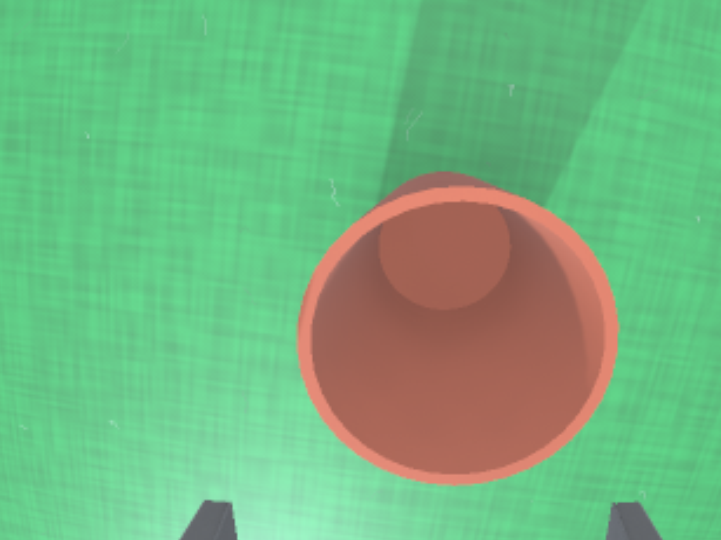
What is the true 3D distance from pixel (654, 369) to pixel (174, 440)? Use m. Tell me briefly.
Roughly 0.18 meters.
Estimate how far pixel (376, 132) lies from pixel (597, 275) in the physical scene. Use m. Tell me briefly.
I'd say 0.103 meters.
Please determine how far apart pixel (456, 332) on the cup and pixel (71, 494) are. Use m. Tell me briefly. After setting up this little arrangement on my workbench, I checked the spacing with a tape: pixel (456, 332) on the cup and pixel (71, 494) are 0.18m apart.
I get 0.18 meters.
